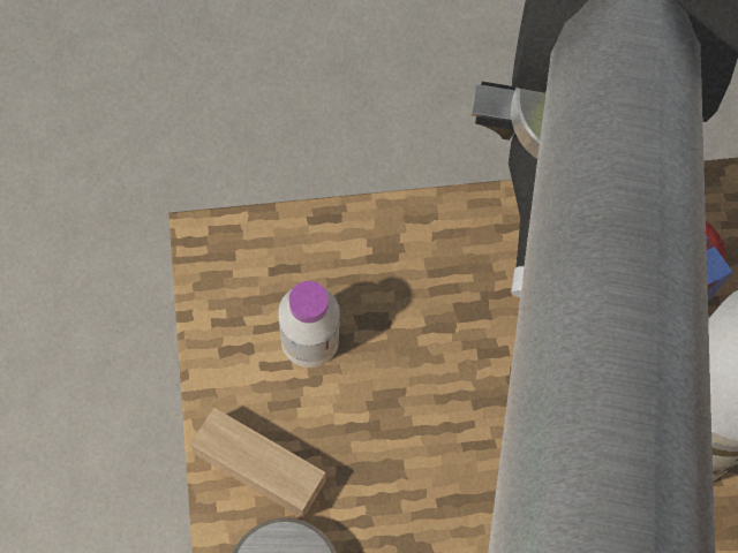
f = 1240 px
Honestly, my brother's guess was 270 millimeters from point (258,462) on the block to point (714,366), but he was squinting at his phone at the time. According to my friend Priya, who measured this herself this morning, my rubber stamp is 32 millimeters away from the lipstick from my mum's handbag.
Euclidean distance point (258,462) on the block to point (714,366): 360 millimeters
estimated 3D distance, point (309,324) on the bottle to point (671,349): 531 millimeters
